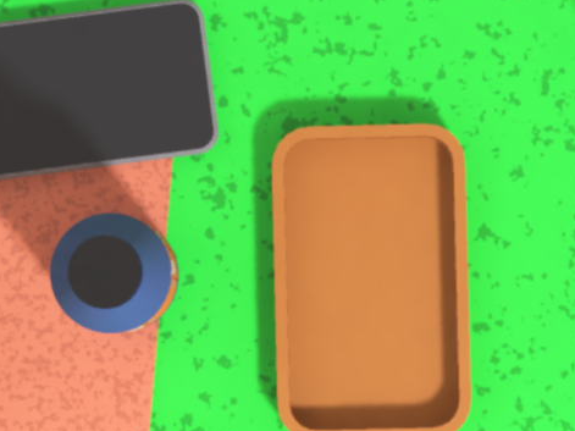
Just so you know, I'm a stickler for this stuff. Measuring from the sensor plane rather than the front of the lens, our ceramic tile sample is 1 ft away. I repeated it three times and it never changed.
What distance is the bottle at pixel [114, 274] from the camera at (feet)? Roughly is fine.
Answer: 5
